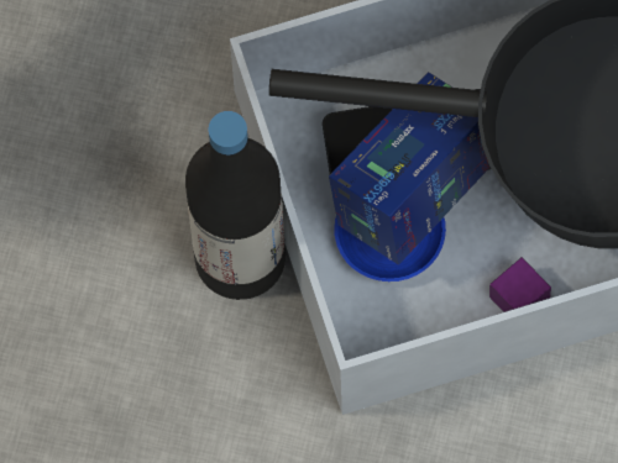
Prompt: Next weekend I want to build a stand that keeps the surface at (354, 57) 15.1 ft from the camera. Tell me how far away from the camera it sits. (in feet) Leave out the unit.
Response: 13.5

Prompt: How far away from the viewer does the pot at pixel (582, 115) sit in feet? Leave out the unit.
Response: 13.1

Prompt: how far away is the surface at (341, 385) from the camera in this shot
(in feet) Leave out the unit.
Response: 13

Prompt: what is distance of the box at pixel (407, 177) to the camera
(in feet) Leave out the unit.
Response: 12.9

